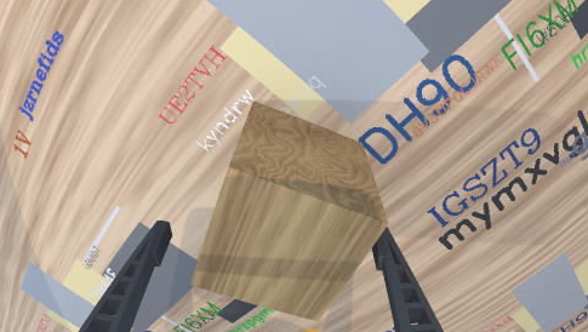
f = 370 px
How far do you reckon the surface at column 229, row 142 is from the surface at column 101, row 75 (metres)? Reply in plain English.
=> They're about 0.064 m apart.
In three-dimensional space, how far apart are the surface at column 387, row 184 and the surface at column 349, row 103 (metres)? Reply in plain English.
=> They're about 0.043 m apart.
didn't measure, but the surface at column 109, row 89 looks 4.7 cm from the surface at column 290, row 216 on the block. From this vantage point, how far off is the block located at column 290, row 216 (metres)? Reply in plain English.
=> Maybe 0.103 m.
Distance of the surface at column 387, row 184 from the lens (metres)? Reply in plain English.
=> Depth: 0.162 m.
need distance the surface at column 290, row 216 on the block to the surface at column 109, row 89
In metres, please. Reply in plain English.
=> It comes to 0.099 m.
